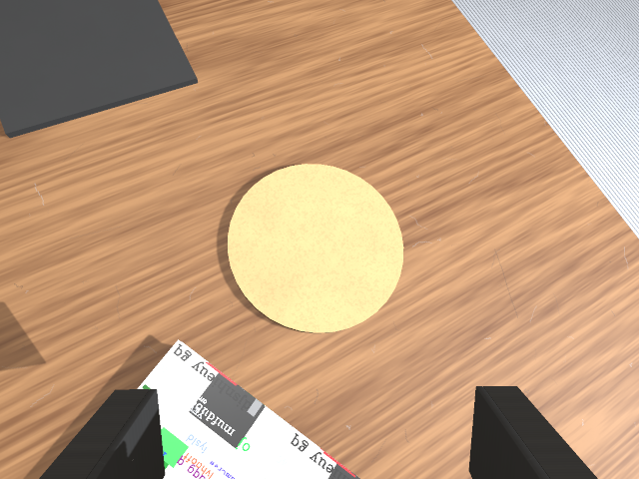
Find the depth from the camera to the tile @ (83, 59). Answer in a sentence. Along the camera's viewing axis, the tile @ (83, 59) is 0.229m out.
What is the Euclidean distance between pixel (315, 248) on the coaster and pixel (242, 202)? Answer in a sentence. Going straight from pixel (315, 248) on the coaster to pixel (242, 202) covers 0.047m.
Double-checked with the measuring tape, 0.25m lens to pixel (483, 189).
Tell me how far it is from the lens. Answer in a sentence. The depth of pixel (483, 189) is 0.25m.
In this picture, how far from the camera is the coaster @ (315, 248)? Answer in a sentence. The camera sees the coaster @ (315, 248) at a depth of 0.216m.
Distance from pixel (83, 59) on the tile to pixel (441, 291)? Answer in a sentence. Measured in 3D, the distance from pixel (83, 59) on the tile to pixel (441, 291) is 0.245m.
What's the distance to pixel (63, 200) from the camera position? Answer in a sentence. Measured from the camera, pixel (63, 200) is 0.208m away.
